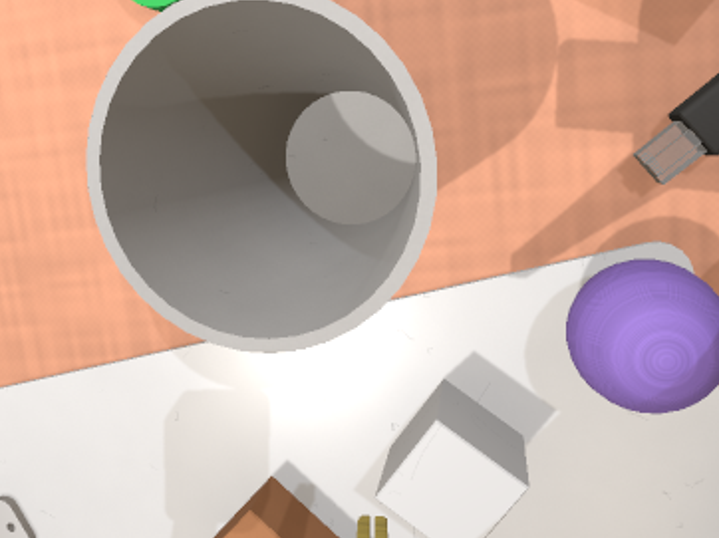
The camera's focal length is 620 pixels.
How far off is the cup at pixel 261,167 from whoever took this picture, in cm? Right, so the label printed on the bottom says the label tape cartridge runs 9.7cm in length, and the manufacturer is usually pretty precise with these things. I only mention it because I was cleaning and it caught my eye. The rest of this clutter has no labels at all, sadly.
Maybe 19cm.
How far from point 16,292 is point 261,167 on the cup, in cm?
Roughly 12.3cm.
